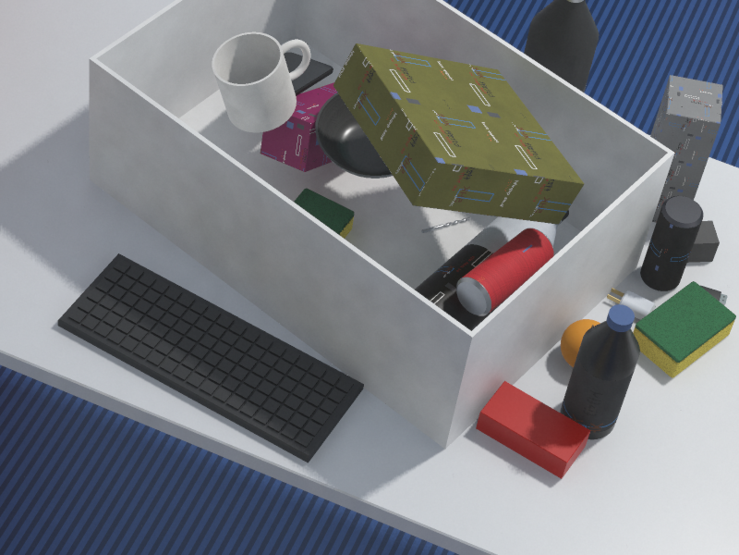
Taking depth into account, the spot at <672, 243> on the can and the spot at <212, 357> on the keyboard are 0.59 meters apart.
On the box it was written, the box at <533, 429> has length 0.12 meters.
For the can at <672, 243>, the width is 0.05 meters.
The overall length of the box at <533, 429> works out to 0.12 meters.
